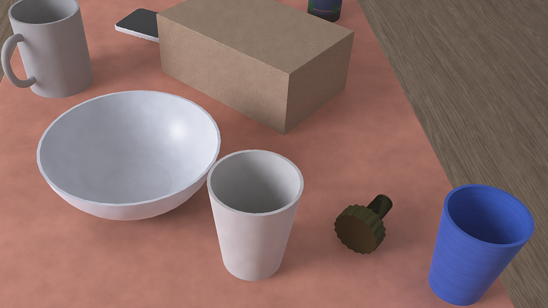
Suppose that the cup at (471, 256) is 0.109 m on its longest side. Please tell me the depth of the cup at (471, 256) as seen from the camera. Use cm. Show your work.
True size = 10.9 cm (your figure)
Opposite edges: (430, 286), (507, 193)
Apparent size = √((507 - 430)² + (286 - 193)²) = 121 px
Focal length ≈ 540 px
Distance = focal length · true size / apparent size = 540 · 10.9 / 121 = 48.6 cm
